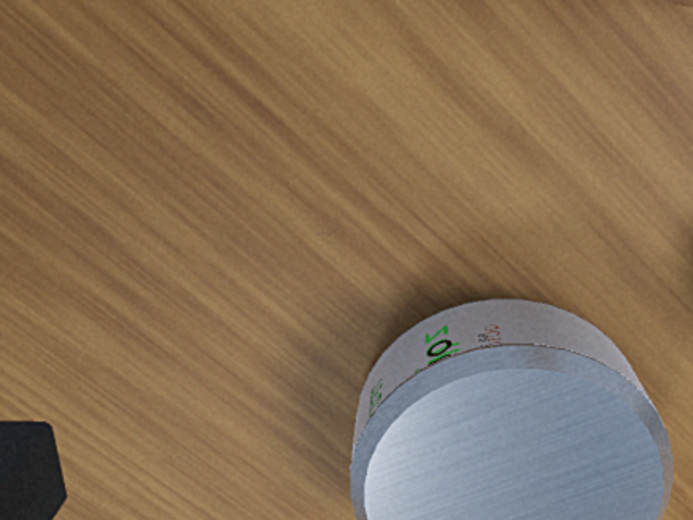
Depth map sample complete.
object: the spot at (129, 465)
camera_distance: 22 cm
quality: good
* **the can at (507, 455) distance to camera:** 17 cm.
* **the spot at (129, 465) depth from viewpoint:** 22 cm.
